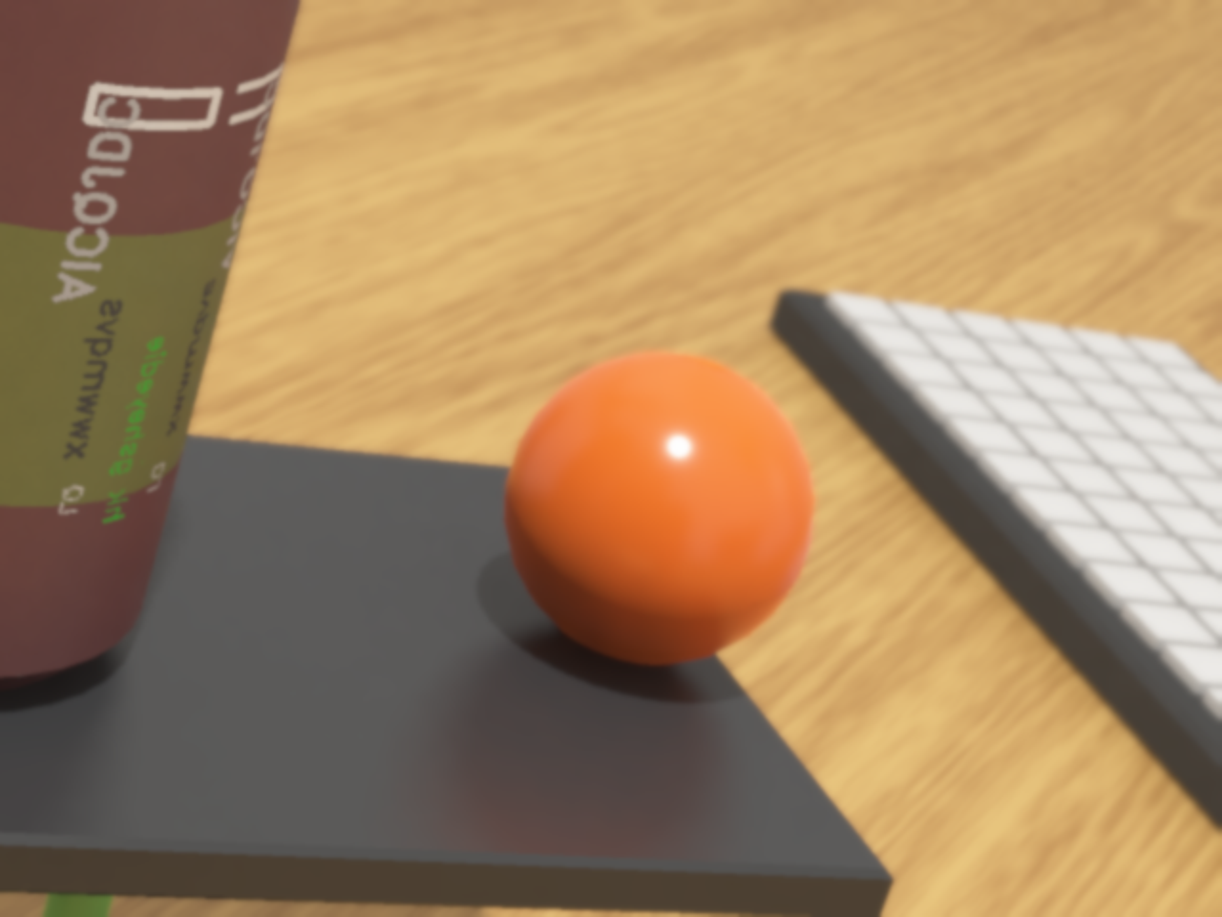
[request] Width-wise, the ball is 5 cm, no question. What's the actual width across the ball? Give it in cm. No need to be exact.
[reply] 5 cm
